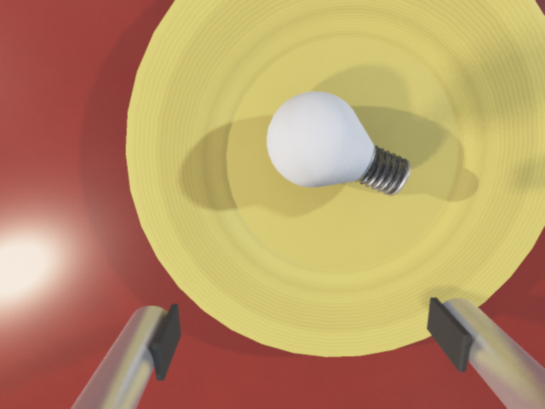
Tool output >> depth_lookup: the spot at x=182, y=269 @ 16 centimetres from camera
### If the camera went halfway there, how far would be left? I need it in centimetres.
8 centimetres

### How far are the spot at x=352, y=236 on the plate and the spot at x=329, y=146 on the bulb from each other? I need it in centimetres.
6.3 centimetres

